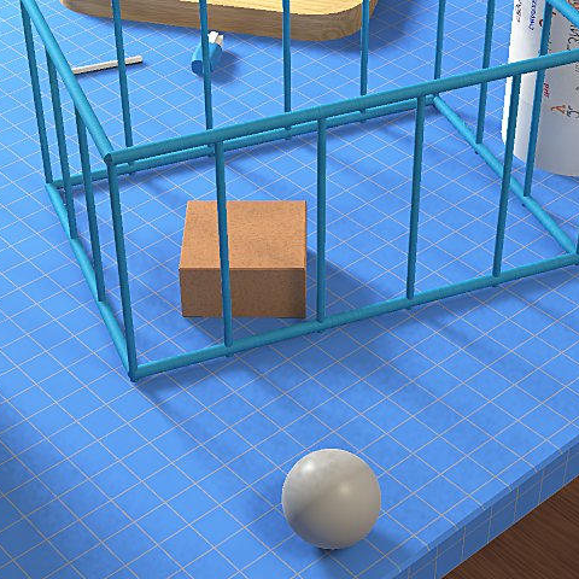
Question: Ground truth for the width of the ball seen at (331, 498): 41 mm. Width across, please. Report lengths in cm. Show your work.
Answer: Real span = 4.1 cm (given)
There's nothing to calculate: the width is 4.1 cm.
